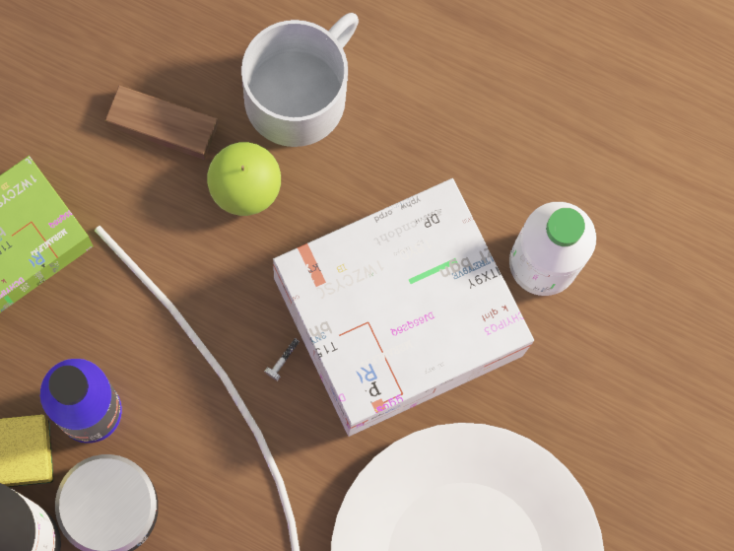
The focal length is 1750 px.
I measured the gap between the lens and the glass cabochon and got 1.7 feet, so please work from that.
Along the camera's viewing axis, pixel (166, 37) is 5 feet out.
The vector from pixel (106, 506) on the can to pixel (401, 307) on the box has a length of 1 foot.
